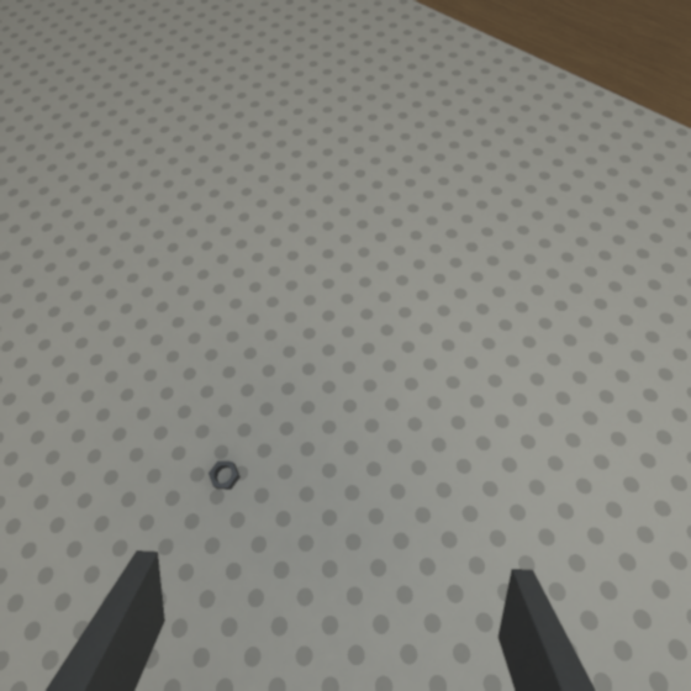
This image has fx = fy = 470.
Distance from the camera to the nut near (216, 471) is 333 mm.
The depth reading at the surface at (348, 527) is 318 mm.
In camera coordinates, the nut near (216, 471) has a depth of 333 mm.
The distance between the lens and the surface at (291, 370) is 371 mm.
